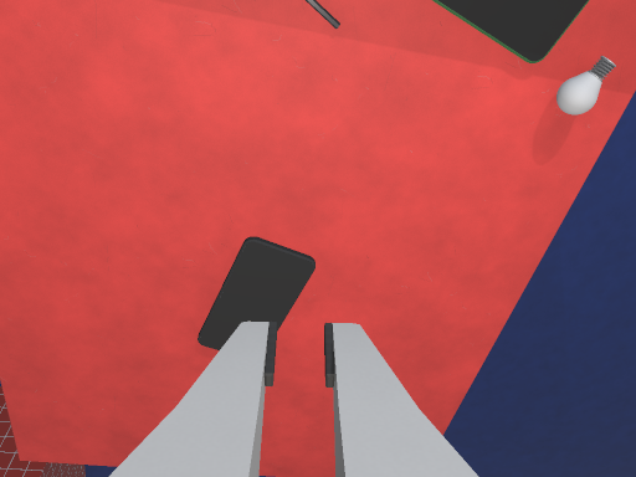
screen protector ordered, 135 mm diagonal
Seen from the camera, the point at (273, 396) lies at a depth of 599 mm.
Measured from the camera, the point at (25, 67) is 370 mm away.
